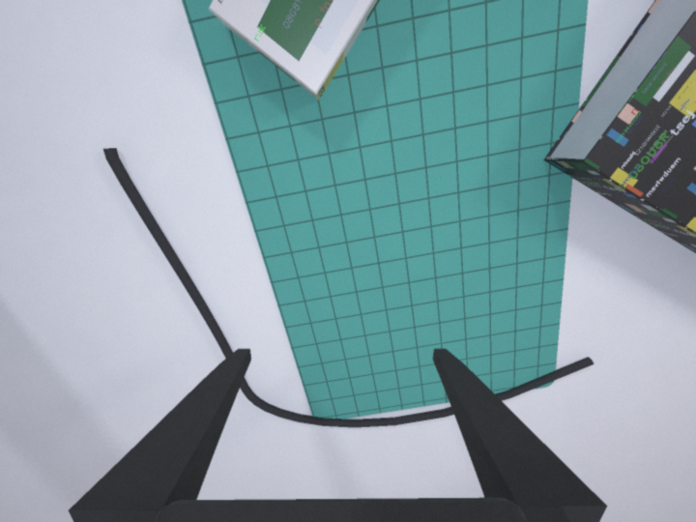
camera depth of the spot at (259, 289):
21.1 cm
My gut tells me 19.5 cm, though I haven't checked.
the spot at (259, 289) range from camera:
21.1 cm
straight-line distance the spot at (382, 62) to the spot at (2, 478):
47.4 cm
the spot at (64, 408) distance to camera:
24.7 cm
